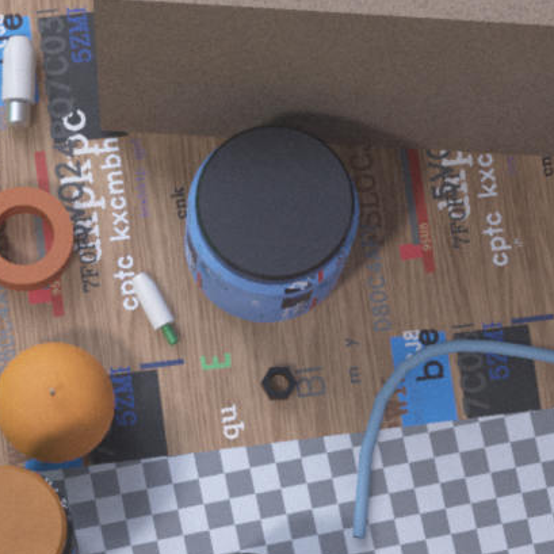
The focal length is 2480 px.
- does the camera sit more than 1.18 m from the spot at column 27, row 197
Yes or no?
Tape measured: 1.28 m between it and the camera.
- yes
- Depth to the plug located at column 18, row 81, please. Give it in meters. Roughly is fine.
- 1.29 m
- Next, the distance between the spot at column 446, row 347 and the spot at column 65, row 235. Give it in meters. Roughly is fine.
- 0.21 m
